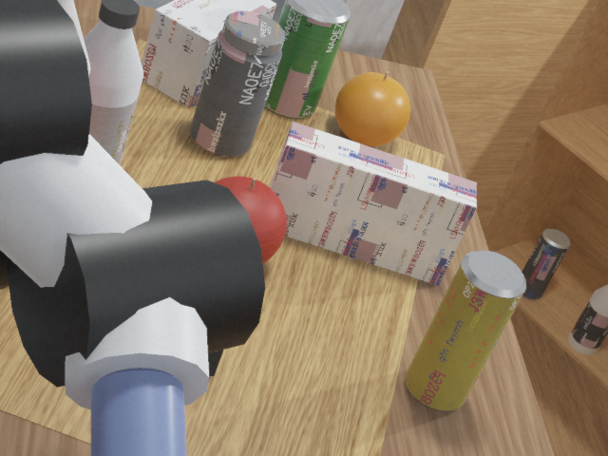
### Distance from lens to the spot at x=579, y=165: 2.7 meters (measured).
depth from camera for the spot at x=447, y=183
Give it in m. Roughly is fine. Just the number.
1.26

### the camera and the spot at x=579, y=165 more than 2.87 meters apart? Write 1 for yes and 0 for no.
0

